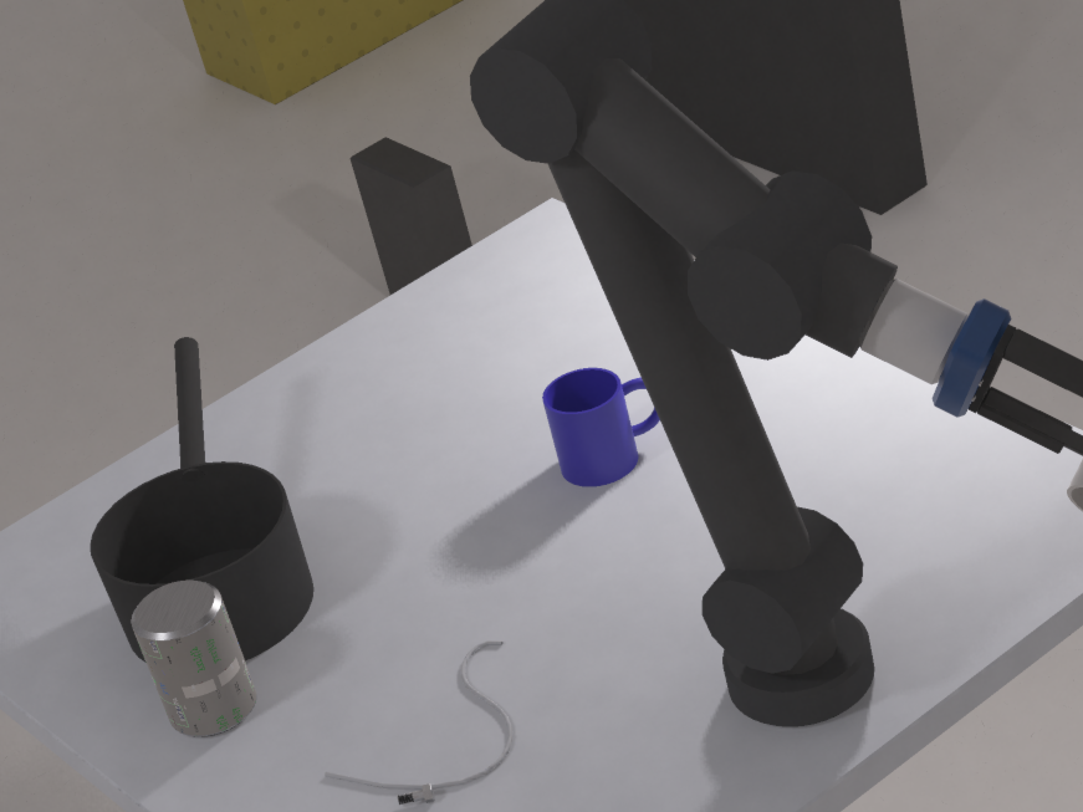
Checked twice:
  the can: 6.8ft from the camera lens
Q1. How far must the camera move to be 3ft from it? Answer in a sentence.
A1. Going by the figure you gave, it's 3.8ft.

